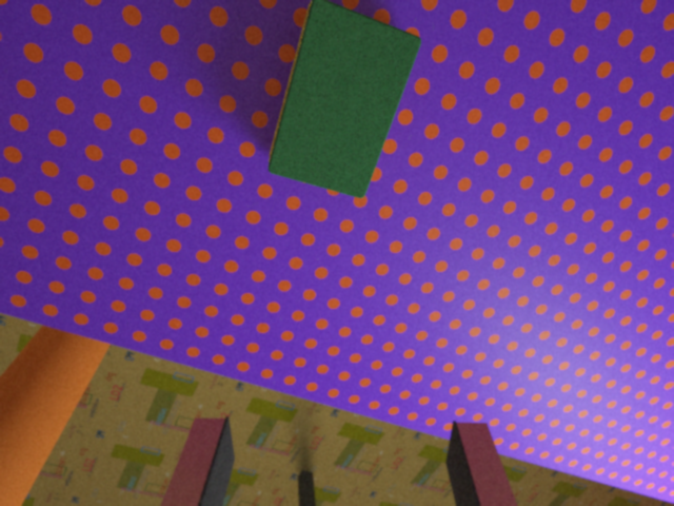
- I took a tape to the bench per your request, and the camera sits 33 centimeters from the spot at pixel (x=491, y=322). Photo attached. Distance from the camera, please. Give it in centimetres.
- 33 centimeters
